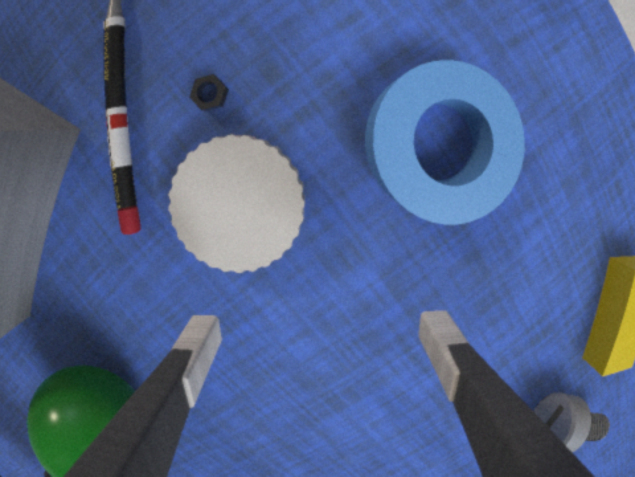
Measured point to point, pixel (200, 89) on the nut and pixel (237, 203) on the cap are 48 mm apart.
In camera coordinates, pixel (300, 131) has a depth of 137 mm.
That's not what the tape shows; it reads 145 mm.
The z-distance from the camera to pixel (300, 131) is 145 mm.
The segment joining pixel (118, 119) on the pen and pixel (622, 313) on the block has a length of 276 mm.
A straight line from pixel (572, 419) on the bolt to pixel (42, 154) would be 305 mm long.
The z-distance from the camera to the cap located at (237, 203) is 137 mm.
